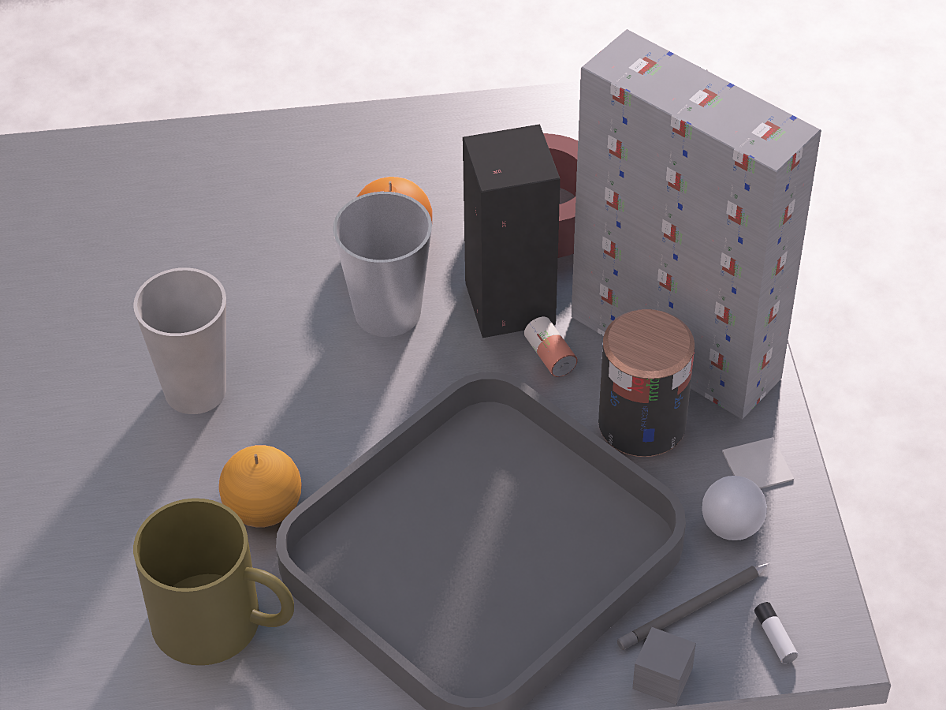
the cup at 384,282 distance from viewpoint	1.75 metres.
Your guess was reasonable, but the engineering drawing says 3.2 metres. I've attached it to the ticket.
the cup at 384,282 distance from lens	3.2 metres.
